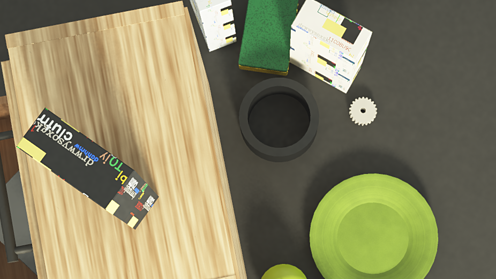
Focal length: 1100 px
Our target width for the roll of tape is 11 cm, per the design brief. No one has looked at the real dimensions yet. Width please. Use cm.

9.6

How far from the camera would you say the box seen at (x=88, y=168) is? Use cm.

84.9

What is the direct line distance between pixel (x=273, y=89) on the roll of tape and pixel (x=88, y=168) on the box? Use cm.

53.2

